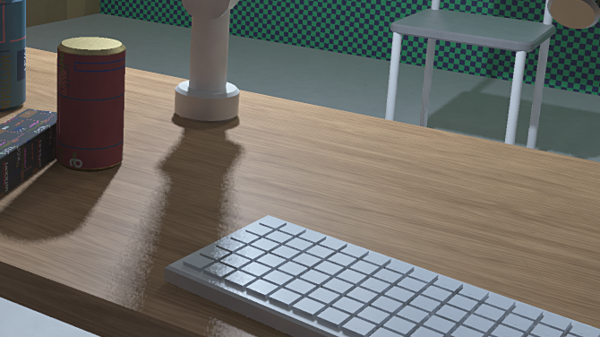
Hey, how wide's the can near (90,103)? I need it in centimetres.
Approximately 6.4cm
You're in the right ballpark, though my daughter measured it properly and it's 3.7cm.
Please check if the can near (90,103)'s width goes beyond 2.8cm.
Yes
